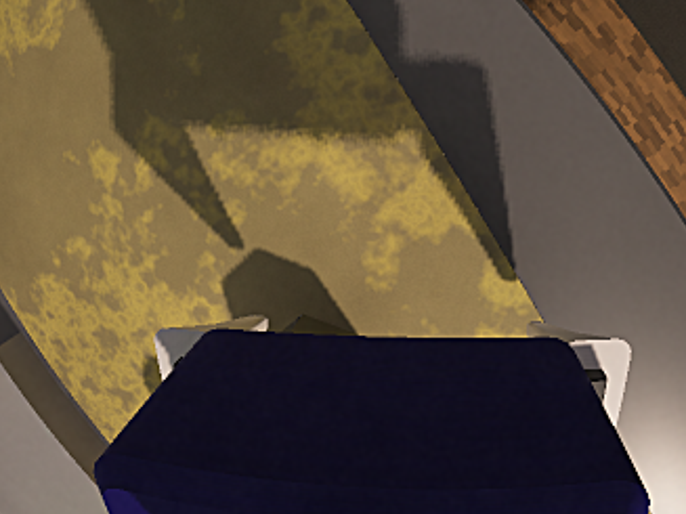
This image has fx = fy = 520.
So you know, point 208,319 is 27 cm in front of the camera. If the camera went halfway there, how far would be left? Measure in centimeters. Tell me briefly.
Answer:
That would be 13.5 cm.
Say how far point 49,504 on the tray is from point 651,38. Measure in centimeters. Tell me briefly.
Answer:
Straight line: 134.6 cm.
